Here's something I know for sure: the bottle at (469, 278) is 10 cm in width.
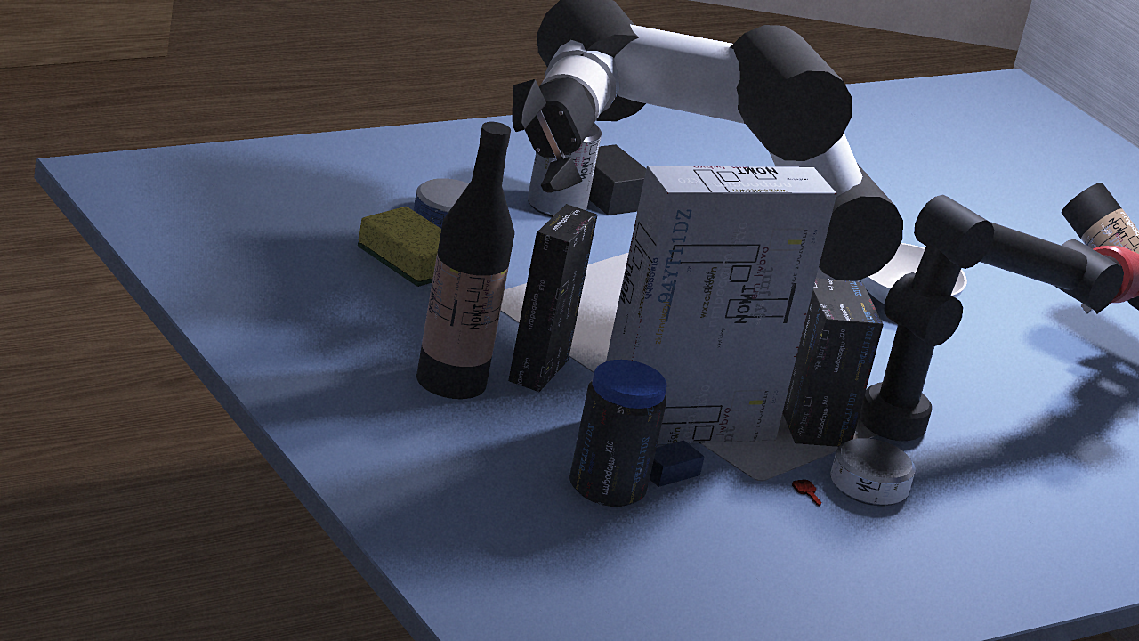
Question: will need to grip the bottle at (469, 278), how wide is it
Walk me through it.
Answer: Actual span ≈ 10.0 cm, as given
So the width is 10.0 cm.
